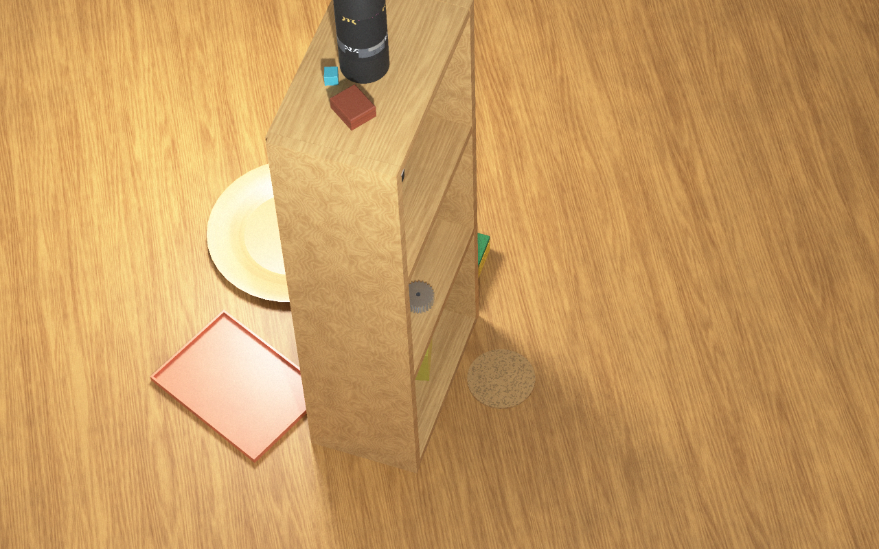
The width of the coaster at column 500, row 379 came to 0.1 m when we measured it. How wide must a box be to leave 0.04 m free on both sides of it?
0.18 m
